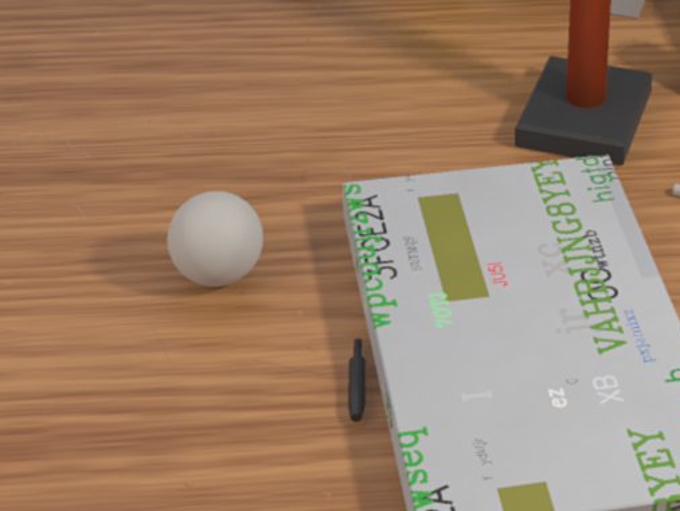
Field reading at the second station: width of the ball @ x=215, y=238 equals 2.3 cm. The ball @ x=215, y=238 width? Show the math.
True size = 2.3 cm (from the question)
So the width is 2.3 cm.
